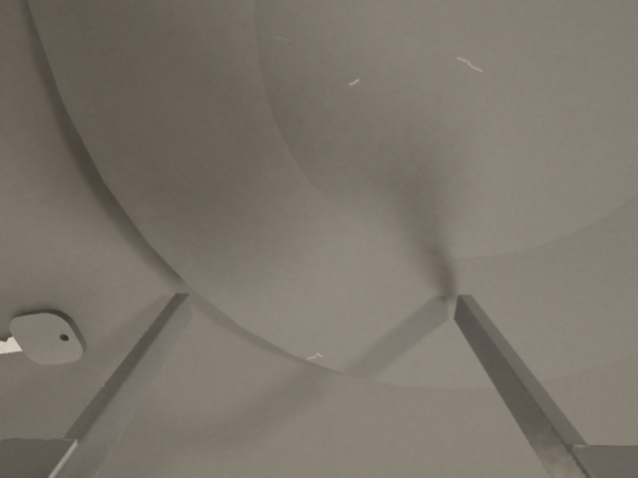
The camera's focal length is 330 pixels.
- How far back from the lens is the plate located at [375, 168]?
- Close to 11.3 cm.
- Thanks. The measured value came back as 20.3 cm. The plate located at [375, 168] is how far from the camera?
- 20.3 cm.
